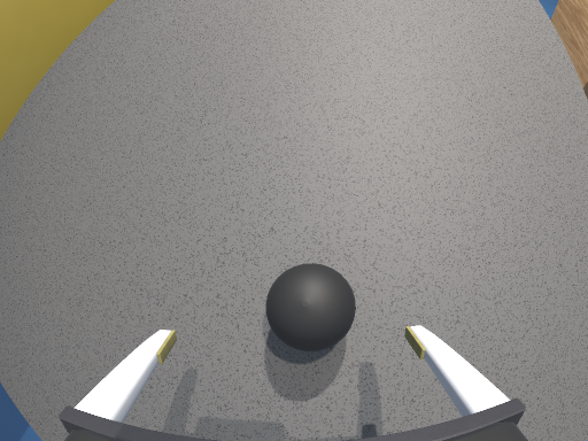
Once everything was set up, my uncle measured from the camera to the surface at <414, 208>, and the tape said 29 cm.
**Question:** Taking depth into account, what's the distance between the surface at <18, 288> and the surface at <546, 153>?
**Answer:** approximately 87.2 cm

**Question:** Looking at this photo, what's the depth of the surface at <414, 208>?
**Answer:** 29 cm

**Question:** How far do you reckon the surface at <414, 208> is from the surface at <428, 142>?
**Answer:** approximately 9.1 cm

